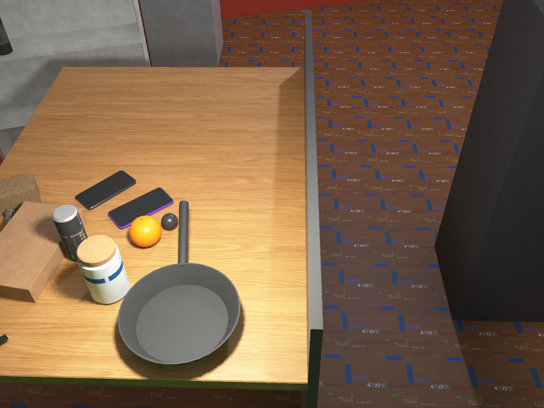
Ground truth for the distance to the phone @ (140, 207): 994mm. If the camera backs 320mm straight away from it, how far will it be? 1314mm
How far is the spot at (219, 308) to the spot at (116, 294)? 162mm
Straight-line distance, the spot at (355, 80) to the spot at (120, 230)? 1589mm
